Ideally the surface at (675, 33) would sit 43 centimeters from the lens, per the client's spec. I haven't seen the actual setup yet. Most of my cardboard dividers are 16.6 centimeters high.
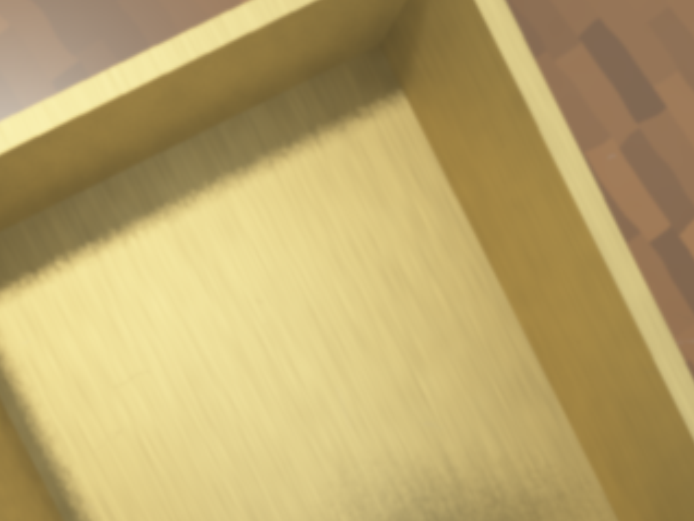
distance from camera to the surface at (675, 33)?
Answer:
Approx. 35.6 centimeters.
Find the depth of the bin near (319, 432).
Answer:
Approx. 32.5 centimeters.
